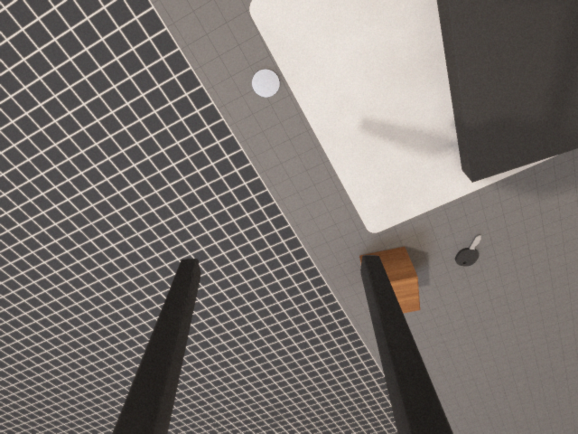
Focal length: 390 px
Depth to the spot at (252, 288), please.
That's 137 cm.

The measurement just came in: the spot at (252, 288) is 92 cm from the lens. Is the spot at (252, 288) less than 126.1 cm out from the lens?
yes

